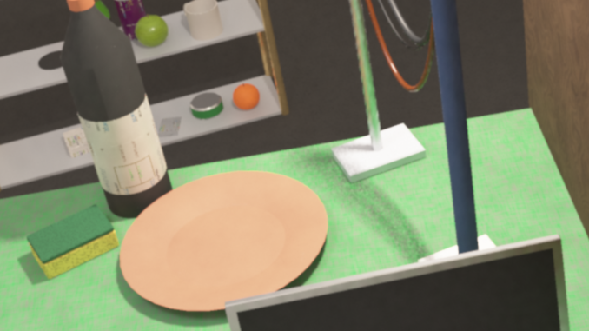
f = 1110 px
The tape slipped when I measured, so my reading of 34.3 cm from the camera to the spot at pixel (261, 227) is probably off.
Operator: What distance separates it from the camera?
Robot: 140.4 cm
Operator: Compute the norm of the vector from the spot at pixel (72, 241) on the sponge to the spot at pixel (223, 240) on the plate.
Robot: 18.8 cm
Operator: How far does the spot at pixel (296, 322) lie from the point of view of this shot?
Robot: 102.6 cm
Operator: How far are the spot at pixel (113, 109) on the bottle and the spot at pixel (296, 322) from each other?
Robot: 46.1 cm
